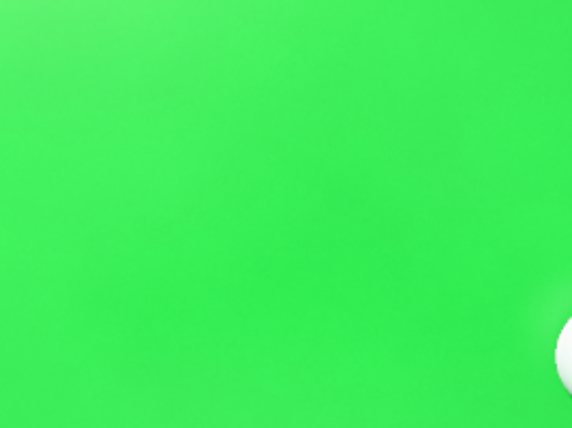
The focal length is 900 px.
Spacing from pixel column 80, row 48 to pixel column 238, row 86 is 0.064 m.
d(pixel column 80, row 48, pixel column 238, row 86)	0.064 m
